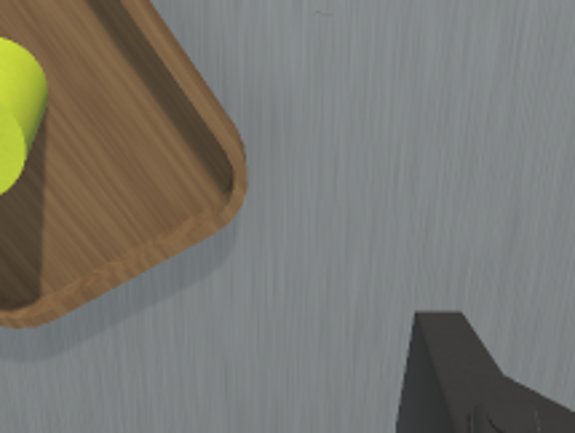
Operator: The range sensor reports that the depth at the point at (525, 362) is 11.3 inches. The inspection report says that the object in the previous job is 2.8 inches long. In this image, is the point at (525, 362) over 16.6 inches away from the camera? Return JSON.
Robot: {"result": false}
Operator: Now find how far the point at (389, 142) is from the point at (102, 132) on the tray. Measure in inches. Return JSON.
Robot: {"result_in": 3}
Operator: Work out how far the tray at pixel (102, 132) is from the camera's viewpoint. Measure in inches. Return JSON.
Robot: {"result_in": 9.1}
